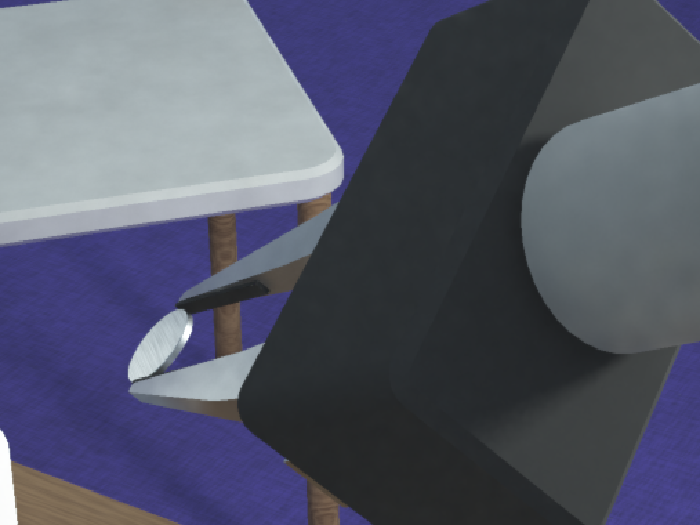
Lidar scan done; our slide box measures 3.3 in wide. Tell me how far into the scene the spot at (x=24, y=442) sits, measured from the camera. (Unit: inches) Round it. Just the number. 88
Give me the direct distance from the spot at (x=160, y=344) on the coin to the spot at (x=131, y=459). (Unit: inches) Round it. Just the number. 64
